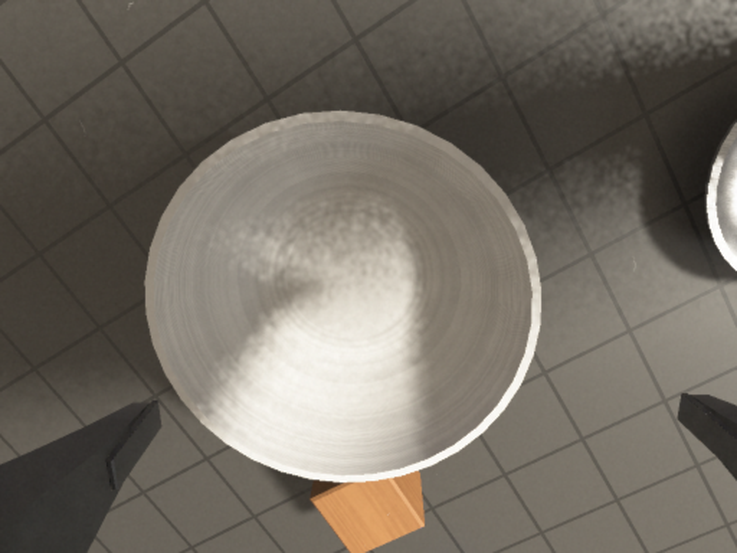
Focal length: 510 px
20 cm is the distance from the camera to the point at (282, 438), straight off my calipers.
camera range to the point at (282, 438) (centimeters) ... 20
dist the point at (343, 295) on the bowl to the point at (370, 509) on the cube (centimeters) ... 9
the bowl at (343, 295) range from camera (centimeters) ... 22
